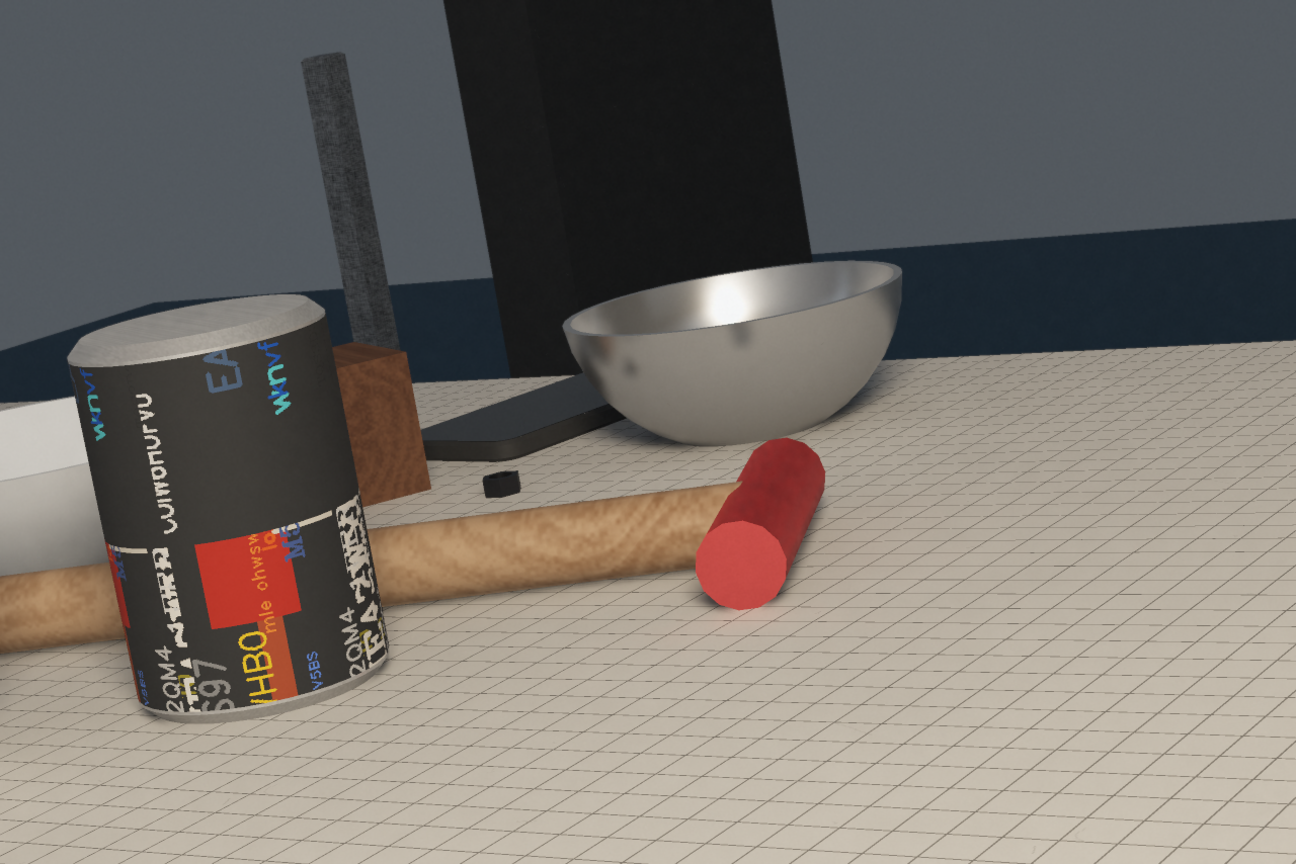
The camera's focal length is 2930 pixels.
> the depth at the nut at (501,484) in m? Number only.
1.062
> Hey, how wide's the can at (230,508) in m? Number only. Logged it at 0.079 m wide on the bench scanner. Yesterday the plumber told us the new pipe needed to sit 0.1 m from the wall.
0.079
